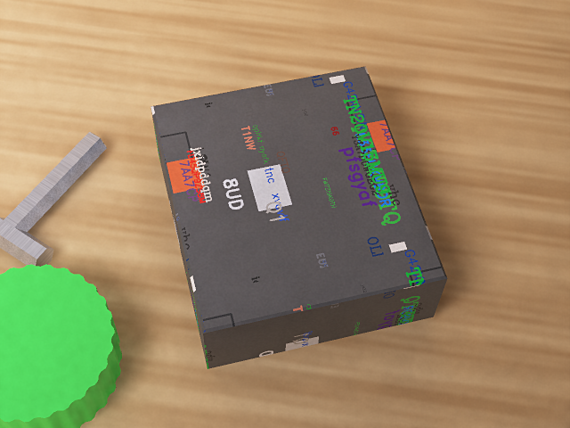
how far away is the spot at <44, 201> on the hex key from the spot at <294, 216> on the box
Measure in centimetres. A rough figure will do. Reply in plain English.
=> Straight-line distance, the spot at <294, 216> on the box to the spot at <44, 201> on the hex key: 9 centimetres.
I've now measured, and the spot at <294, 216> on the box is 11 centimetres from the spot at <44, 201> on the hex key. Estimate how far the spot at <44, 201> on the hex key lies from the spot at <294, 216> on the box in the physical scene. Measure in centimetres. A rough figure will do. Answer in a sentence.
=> Taking depth into account, the spot at <294, 216> on the box and the spot at <44, 201> on the hex key are 11 centimetres apart.
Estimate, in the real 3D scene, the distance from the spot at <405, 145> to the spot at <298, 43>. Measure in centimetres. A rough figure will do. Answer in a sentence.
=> In the real scene, the spot at <405, 145> and the spot at <298, 43> are separated by 8 centimetres, point to point.
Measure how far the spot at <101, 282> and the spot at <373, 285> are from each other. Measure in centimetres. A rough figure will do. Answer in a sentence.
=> The Euclidean distance from the spot at <101, 282> to the spot at <373, 285> measures 11 centimetres.
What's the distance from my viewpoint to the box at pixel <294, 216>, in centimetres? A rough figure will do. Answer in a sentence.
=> The box at pixel <294, 216> has a depth from the camera of 37 centimetres.
